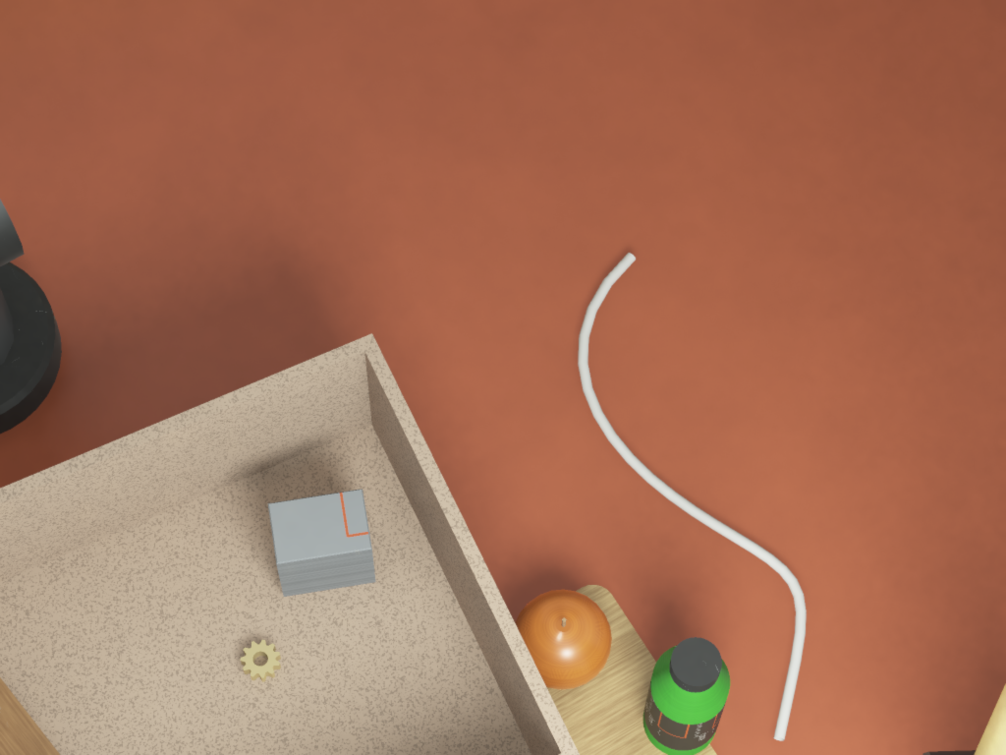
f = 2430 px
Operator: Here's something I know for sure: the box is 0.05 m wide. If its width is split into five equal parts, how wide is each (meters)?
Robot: 0.01 m
